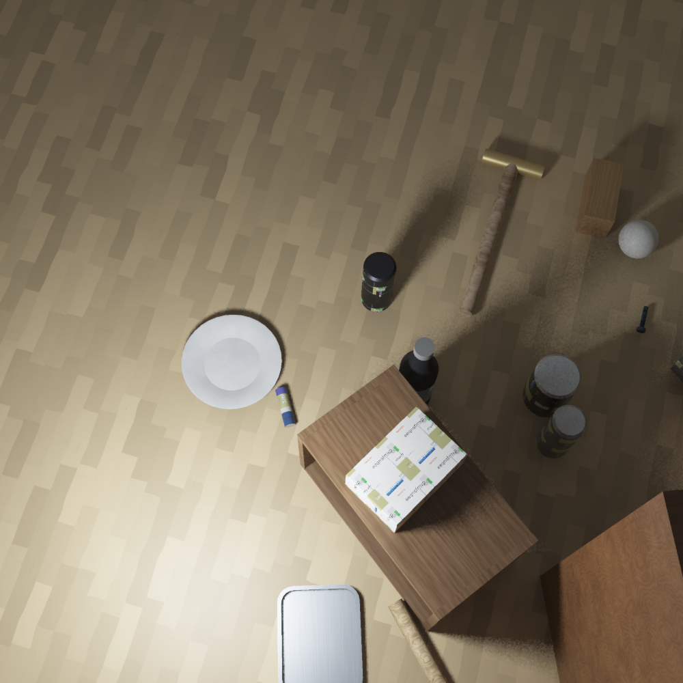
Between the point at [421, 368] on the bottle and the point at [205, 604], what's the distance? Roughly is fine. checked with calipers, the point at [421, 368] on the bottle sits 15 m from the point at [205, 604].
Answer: 15 m can't be right. It looks like about 0.5 m.
